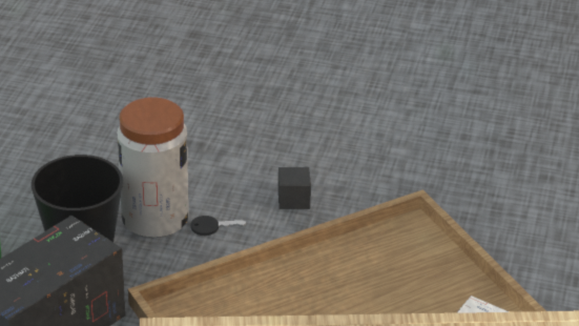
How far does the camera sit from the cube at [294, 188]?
156 cm
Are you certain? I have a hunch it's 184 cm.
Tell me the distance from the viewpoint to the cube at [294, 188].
156 cm
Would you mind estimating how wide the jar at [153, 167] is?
6 cm
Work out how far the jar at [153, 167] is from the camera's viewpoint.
149 cm
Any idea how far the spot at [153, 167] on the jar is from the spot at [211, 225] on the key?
10 cm
